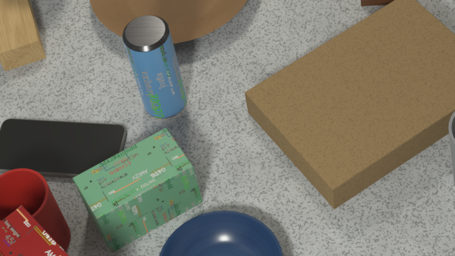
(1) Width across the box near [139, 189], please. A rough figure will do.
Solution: The span of the box near [139, 189] from edge to edge is 12 centimetres.
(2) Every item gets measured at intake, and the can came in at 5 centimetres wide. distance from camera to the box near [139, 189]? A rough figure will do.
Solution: The depth of the box near [139, 189] is 104 centimetres.
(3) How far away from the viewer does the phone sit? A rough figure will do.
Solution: The z-distance from the camera to the phone is 116 centimetres.
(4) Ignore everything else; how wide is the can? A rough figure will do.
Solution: In reality, the can is 5 centimetres wide.
